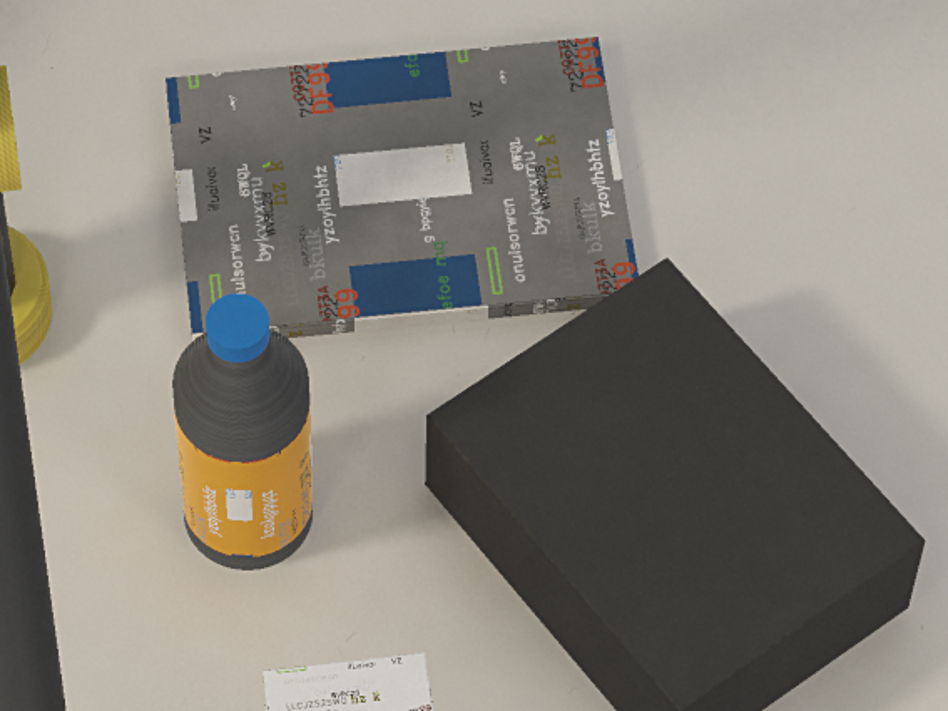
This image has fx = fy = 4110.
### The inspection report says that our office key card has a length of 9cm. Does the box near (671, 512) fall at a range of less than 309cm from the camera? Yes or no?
Yes

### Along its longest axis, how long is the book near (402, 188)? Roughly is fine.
23cm

